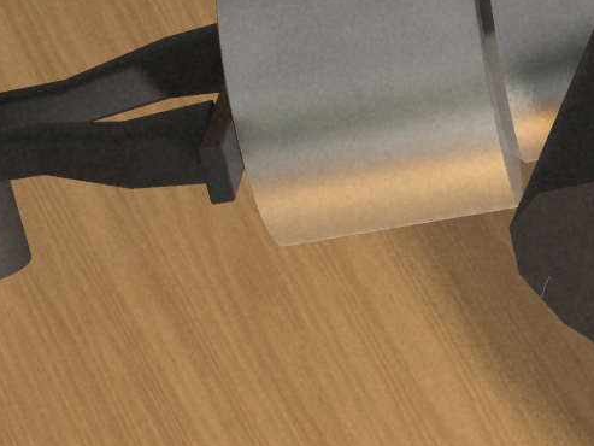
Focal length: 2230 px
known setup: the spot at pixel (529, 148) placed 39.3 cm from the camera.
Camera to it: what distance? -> 39.3 cm.
